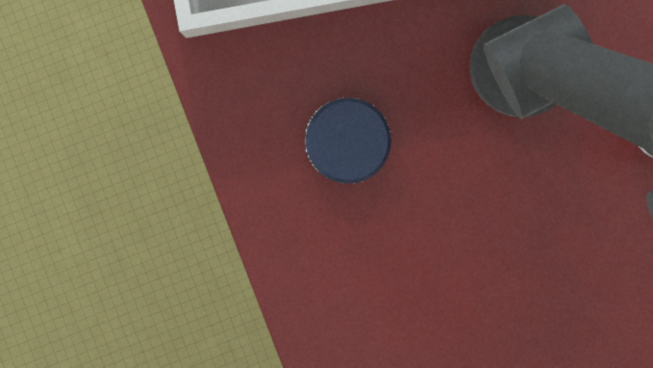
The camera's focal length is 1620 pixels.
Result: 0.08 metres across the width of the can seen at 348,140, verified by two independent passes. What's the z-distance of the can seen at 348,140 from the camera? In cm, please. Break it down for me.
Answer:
Real span ≈ 8.0 cm (your figure)
Opposite edges: (318, 110), (378, 170)
Span in the image = √((378 - 318)² + (170 - 110)²) = 85 px
Distance = focal length · real span / span in the image = 1620 · 8.0 / 85 = 152.5 cm
